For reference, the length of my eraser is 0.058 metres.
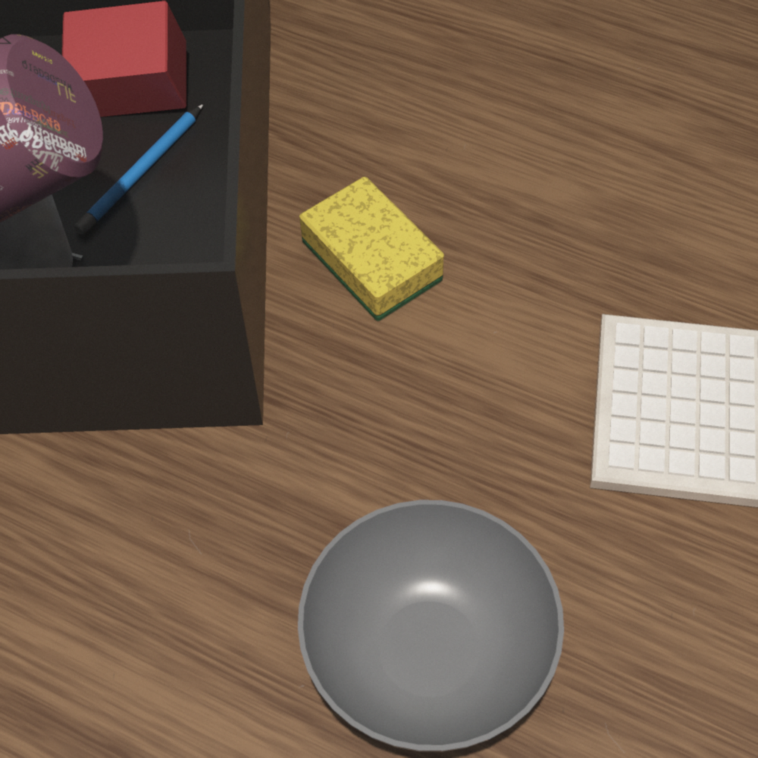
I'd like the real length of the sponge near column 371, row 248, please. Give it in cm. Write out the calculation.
Distance from the camera: about 93.1 cm
Endpoints: (326, 198), (418, 296)
Span in the image = sqrt((418 - 326)^2 + (296 - 198)^2) = 134 px
Focal length: about 1320 px
Real span = distance from the camera * span in the image / focal length = 93.1 * 134 / 1320 = 9.5 cm
